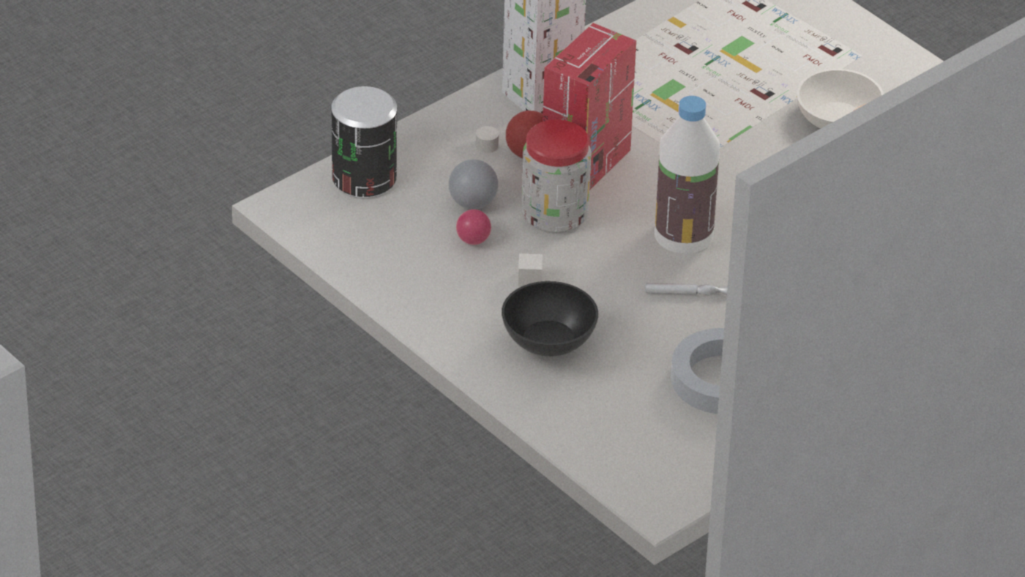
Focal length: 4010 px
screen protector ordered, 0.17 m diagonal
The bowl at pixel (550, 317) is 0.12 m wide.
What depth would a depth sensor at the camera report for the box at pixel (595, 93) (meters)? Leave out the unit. 5.19
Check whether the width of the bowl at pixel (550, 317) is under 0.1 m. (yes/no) No
